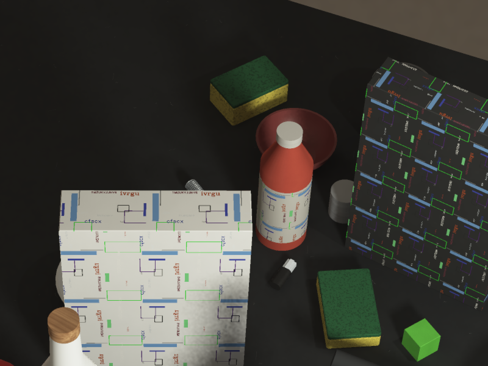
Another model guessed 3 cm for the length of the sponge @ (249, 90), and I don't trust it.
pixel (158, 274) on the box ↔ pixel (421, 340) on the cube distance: 35 cm.
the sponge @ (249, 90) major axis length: 10 cm.
